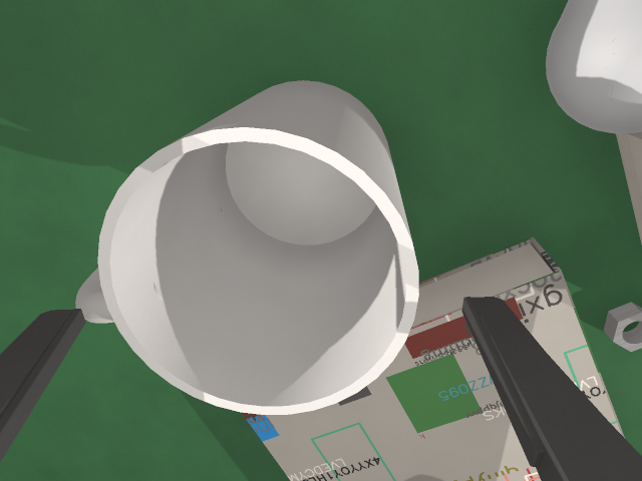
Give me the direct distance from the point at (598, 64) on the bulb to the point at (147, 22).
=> It comes to 17.1 centimetres.
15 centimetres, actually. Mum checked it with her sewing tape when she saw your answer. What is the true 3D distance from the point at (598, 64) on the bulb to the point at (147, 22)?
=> It comes to 15 centimetres.
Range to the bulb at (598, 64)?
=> 13.3 centimetres from the camera.
